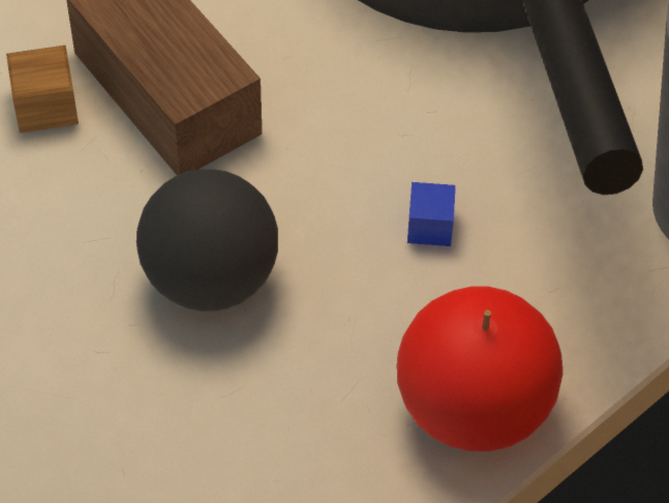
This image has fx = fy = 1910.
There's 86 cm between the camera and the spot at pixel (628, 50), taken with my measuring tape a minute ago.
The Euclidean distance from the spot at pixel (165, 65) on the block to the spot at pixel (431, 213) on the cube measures 13 cm.
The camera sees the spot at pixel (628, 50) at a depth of 86 cm.
